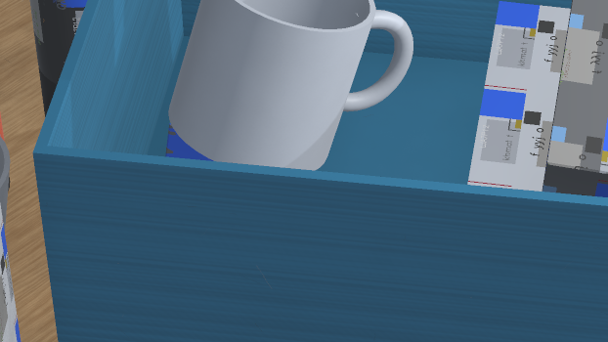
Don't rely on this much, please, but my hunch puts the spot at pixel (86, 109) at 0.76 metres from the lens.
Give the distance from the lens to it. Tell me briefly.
The z-distance from the camera to the spot at pixel (86, 109) is 1.33 metres.
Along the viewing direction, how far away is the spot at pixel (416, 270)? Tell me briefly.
Along the camera's viewing axis, the spot at pixel (416, 270) is 1.26 metres out.
